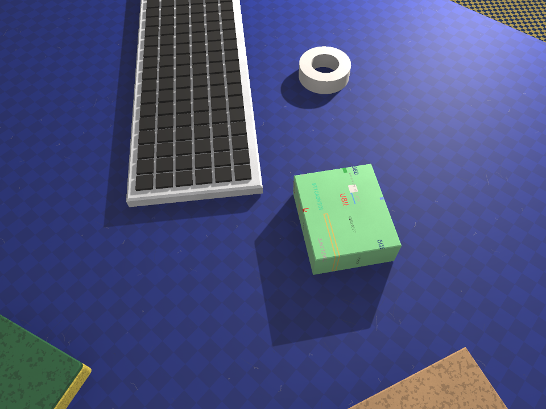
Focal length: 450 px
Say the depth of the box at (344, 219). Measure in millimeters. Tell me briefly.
The box at (344, 219) sits about 387 mm away.
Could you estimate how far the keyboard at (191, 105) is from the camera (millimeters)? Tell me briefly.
About 485 mm from the camera.
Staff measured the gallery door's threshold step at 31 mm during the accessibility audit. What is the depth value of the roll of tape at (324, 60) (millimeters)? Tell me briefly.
Its depth is about 527 mm.
